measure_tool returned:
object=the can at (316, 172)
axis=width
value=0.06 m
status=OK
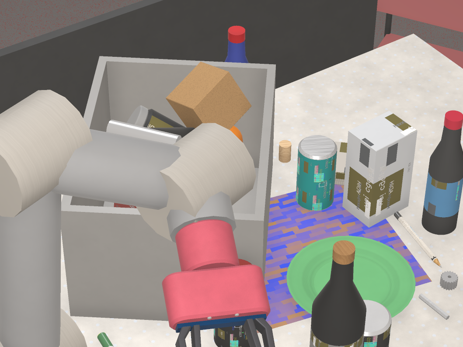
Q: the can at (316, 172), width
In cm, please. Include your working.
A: True span ~ 6.0 cm (your figure)
So the width is 6.0 cm.
